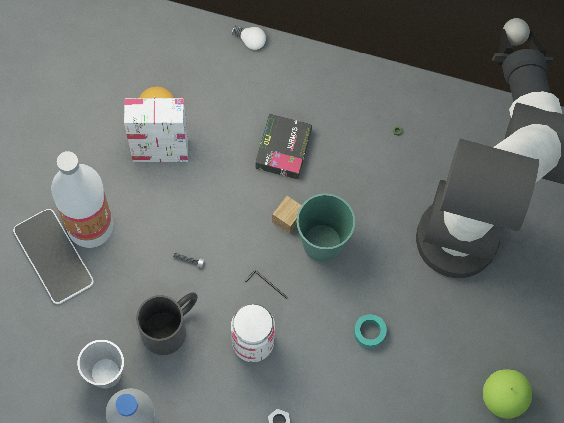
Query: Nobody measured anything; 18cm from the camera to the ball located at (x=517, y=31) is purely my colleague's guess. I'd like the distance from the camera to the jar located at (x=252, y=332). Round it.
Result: 214cm
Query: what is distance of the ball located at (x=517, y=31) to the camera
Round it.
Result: 225cm
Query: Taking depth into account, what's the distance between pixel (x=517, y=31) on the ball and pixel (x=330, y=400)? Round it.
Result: 65cm
